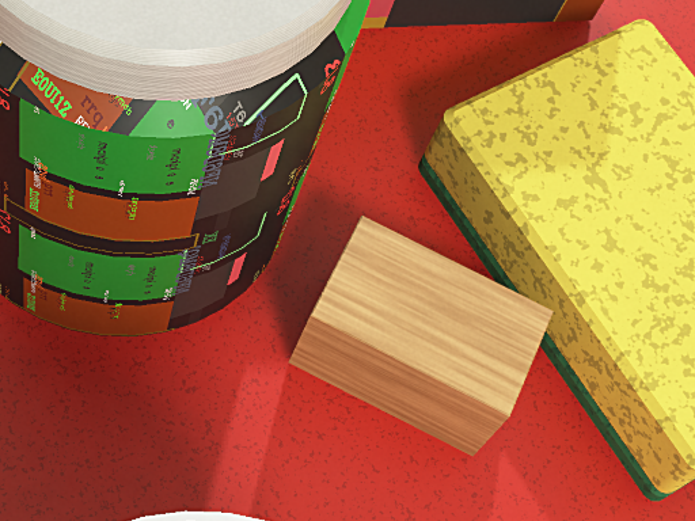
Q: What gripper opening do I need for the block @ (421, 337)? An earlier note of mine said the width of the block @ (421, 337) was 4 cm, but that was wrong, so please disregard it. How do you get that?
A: Depth ≈ 32.6 cm
Endpoints: (323, 289), (520, 387)
Size in the image = √((520 − 323)² + (387 − 289)²) = 220 px
Focal length ≈ 1450 px
True size = depth × size in the image / focal length = 32.6 × 220 / 1450 = 4.9 cm
